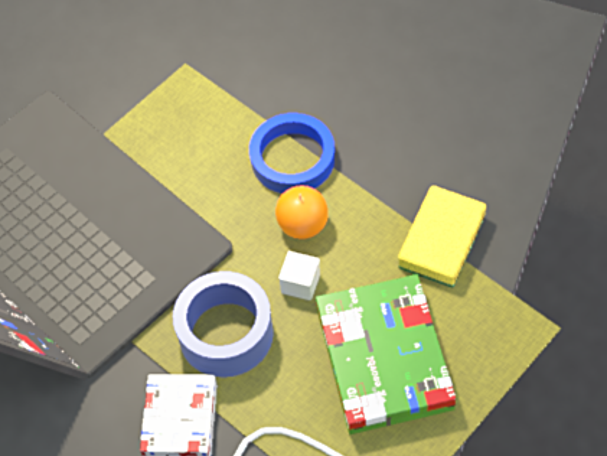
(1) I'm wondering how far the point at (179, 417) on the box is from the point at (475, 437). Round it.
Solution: About 0.9 m.
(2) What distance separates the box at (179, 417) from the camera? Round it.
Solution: About 1.3 m.
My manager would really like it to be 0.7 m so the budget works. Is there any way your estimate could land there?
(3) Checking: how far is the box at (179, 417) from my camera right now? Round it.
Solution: About 1.3 m.
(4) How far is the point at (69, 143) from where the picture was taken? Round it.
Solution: About 1.5 m.
